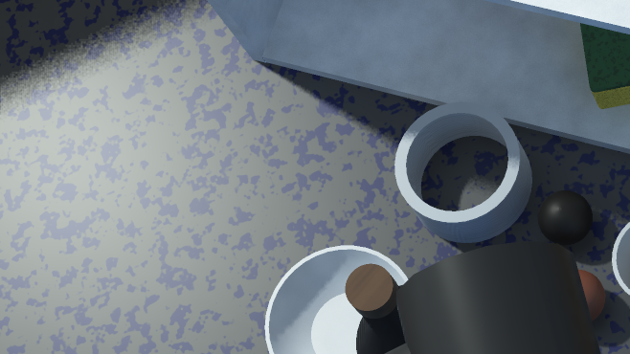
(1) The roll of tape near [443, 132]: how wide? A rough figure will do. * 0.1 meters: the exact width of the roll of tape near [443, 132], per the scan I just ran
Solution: 0.1 meters
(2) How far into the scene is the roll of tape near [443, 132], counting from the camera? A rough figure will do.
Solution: 2 meters
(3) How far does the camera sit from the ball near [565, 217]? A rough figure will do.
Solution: 2 meters
